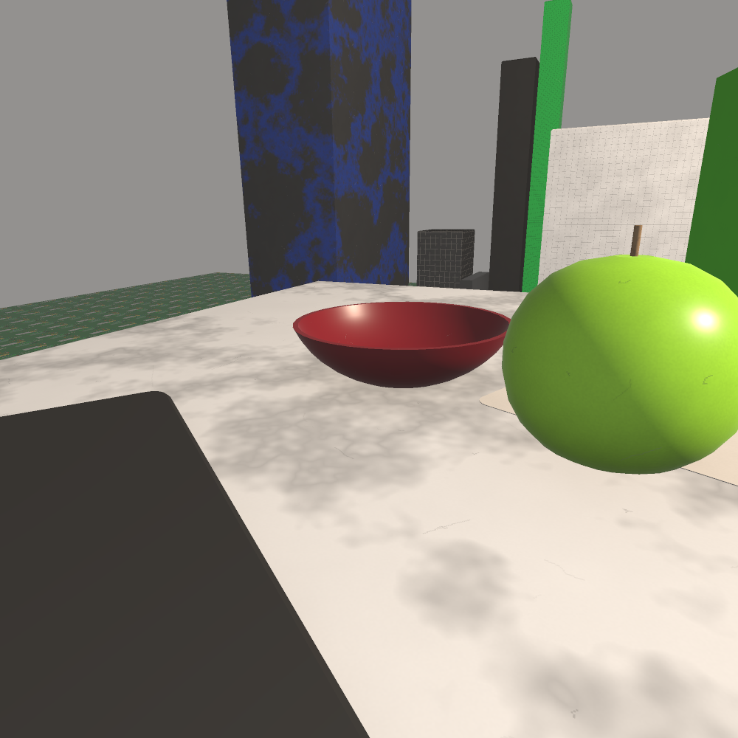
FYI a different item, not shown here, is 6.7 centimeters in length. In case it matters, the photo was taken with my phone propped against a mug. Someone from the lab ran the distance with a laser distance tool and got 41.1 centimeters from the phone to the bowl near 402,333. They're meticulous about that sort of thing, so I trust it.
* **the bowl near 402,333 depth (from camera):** 41.1 centimeters
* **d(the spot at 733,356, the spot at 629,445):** 4.6 centimeters
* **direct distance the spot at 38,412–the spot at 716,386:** 30.3 centimeters
